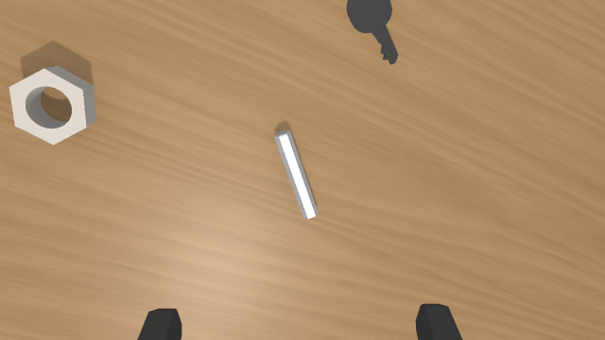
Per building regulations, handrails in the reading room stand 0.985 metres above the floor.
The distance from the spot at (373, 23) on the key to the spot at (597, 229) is 0.226 metres.
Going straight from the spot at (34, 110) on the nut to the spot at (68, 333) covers 0.141 metres.
